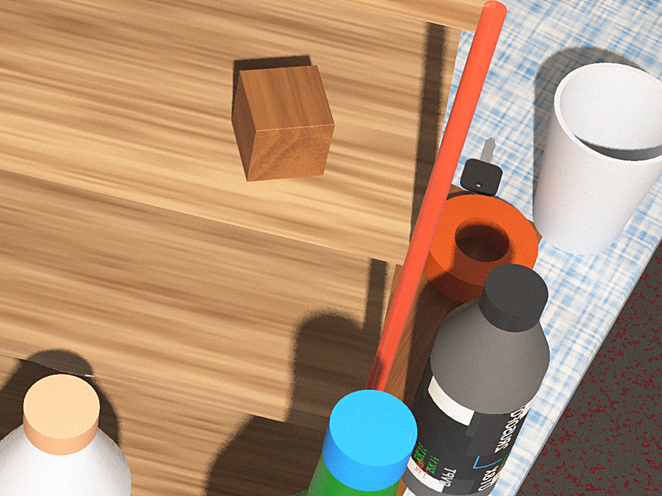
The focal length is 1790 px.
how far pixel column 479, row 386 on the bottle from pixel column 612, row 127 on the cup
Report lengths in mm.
around 256 mm
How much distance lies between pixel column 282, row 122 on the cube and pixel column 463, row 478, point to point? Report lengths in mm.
around 301 mm
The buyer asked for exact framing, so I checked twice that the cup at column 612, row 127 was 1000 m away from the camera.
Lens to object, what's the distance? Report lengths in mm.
It looks closer to 1045 mm, so I'd double-check that 1000 m.
